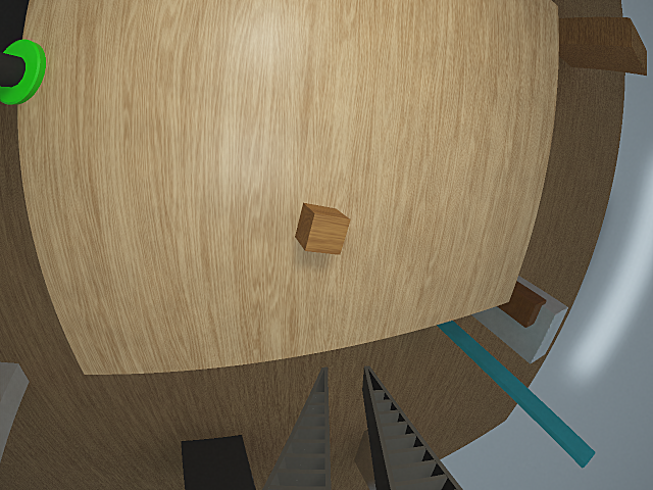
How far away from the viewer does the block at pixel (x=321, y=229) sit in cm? 40.3
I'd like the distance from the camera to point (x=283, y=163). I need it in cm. 40.3
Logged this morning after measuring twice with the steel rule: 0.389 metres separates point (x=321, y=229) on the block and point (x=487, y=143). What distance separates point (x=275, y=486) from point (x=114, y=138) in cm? 40.7
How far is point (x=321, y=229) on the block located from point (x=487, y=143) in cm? 38.9
